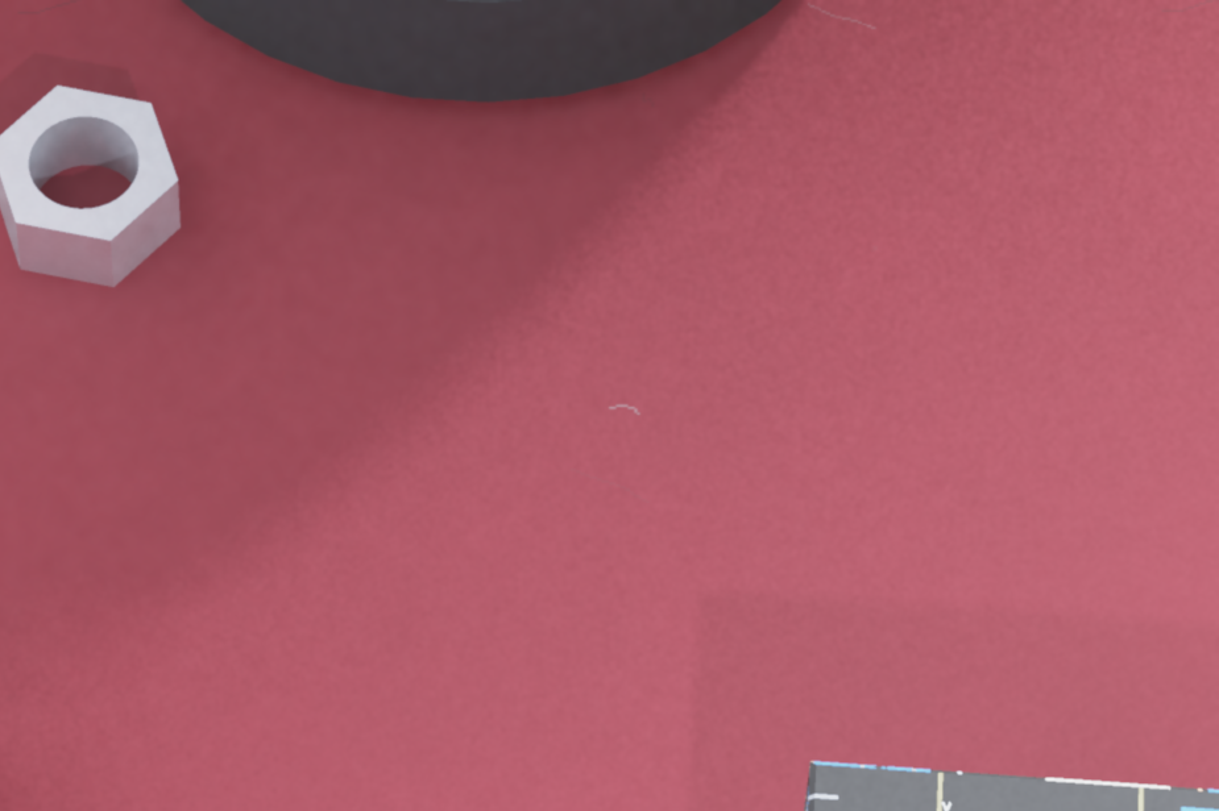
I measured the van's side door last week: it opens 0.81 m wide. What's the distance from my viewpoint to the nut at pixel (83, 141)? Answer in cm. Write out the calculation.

Physical span ≈ 2.7 cm
Endpoints: (3, 213), (169, 158)
Span in pixels = √((169 − 3)² + (213 − 158)²) = 175 px
Focal length ≈ 6100 px
Distance = focal length × physical span ÷ span in pixels = 6100 × 2.7 ÷ 175 = 94.1 cm
